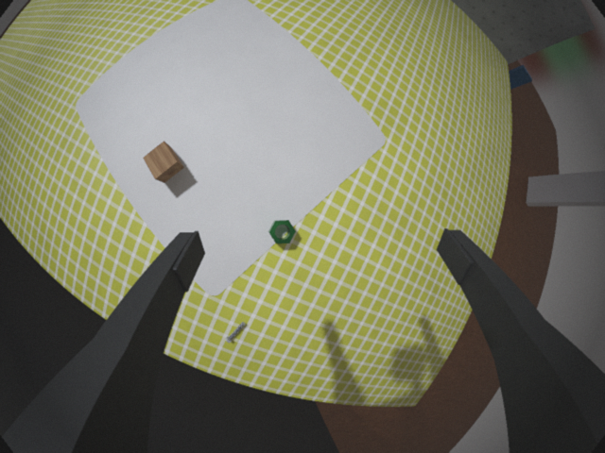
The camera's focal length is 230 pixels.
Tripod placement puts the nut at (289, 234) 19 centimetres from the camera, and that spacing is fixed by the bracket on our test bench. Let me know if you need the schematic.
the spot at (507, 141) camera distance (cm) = 29.3
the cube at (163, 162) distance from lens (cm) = 15.1
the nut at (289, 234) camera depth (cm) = 19
